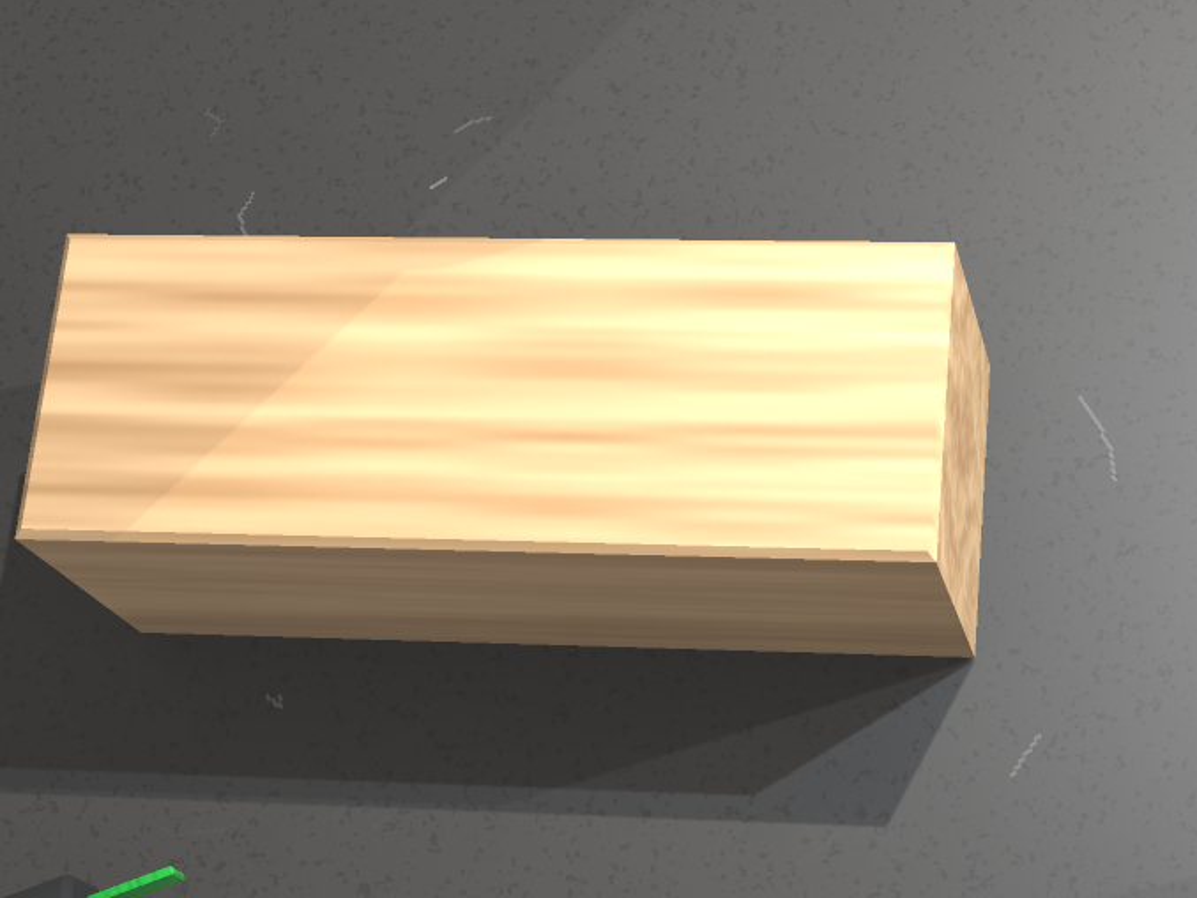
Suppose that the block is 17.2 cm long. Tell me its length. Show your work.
Physical span = 17.2 cm (your figure)
Answer: 17.2 cm
